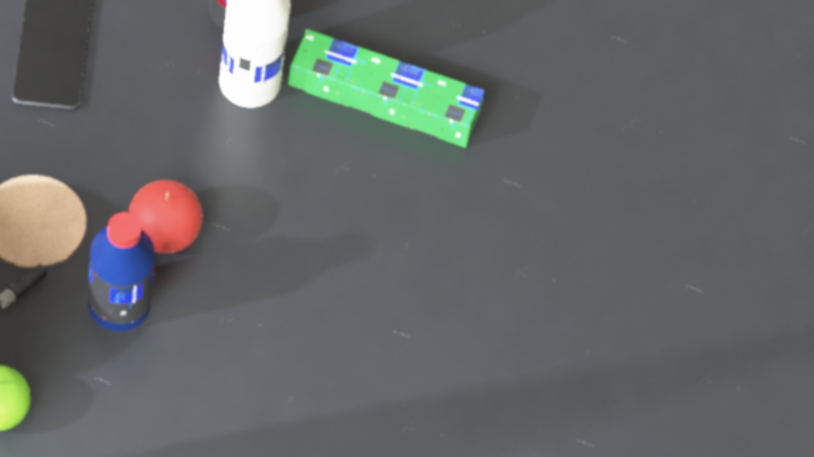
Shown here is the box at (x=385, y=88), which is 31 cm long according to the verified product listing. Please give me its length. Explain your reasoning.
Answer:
Actual size = 31.0 cm, as given
There's nothing to calculate: the length is 31.0 cm.
